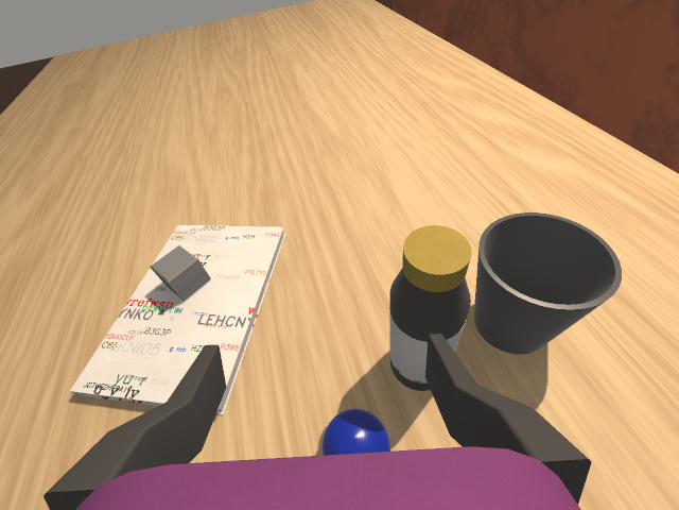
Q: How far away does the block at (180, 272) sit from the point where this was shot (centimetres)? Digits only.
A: 27.4
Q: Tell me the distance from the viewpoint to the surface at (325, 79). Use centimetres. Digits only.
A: 60.5
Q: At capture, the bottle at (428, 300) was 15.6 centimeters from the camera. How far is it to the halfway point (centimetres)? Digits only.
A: 7.8
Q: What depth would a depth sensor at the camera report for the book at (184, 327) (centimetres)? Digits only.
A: 27.2
